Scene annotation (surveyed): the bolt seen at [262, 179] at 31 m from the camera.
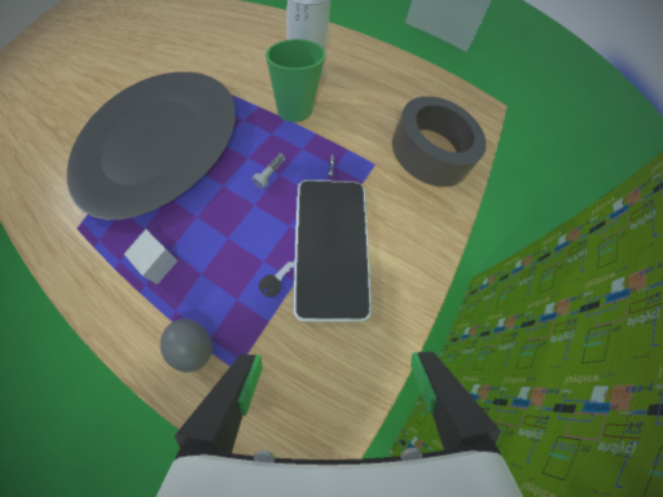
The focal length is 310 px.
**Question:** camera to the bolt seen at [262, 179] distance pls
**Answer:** It looks closer to 30.7 cm, so I'd double-check that 31 m.

